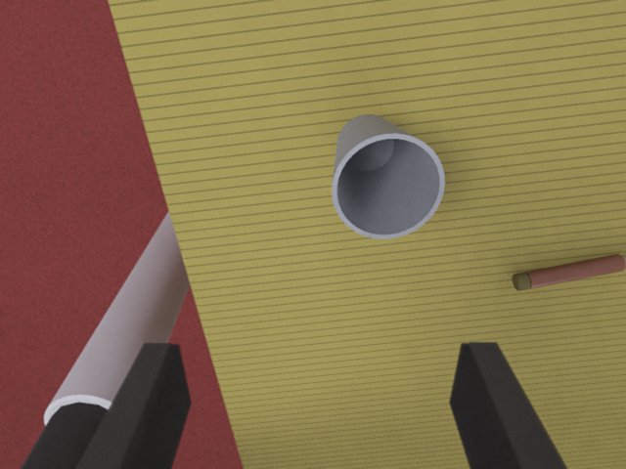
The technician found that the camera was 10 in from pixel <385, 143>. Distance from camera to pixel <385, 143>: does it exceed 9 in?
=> yes
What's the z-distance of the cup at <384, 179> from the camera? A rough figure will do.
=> about 10 in
